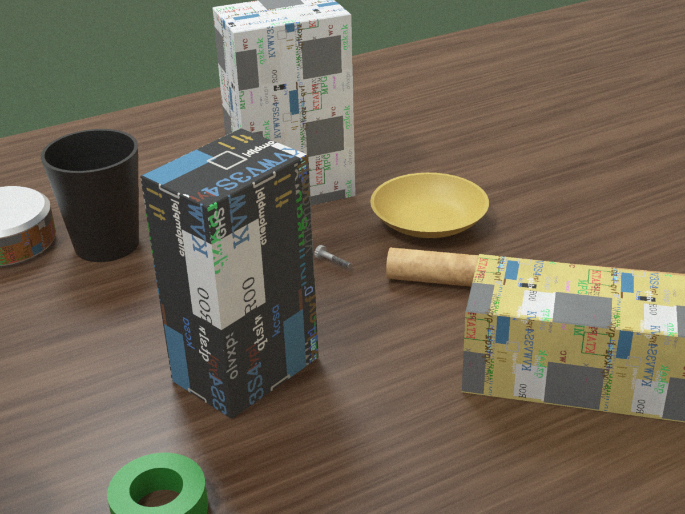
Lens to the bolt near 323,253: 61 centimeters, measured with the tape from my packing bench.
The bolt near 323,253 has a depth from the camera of 61 centimeters.
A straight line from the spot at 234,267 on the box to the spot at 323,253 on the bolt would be 16 centimeters long.
